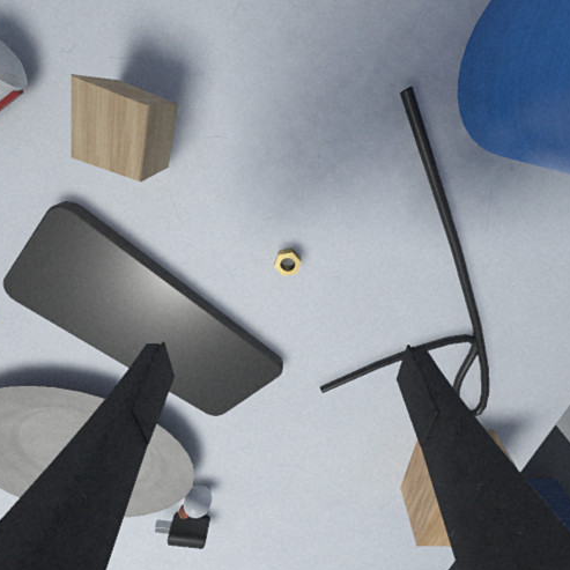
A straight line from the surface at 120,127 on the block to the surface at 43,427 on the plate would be 25.4 cm long.
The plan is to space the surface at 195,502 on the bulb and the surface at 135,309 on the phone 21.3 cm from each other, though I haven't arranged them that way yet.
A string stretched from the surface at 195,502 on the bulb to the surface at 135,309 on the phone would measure 20.4 cm.
